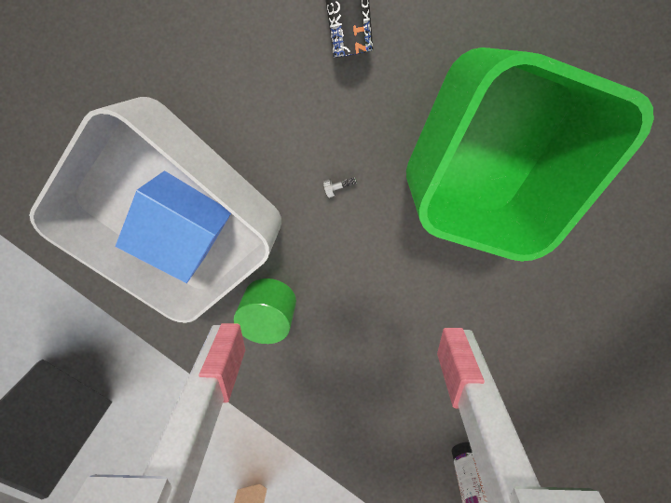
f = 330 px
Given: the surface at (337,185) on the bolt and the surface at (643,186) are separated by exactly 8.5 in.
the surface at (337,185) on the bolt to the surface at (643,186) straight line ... 8.5 in
